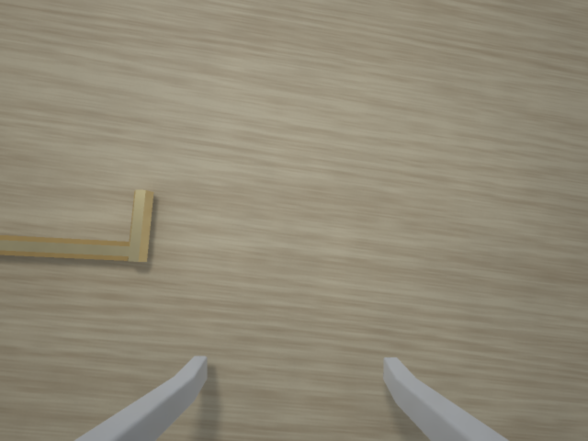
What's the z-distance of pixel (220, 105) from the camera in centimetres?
14.7 cm
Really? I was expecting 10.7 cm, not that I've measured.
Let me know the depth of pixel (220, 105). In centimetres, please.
14.7 cm
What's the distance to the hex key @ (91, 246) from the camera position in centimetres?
12.9 cm
